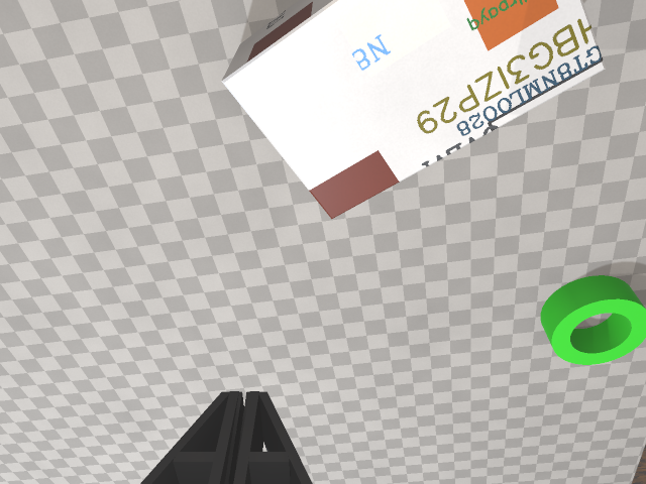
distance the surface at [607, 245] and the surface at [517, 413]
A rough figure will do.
0.15 m.
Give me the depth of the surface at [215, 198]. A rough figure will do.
0.25 m.
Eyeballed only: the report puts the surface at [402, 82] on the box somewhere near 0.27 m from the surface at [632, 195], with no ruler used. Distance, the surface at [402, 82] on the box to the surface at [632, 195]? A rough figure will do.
0.15 m.
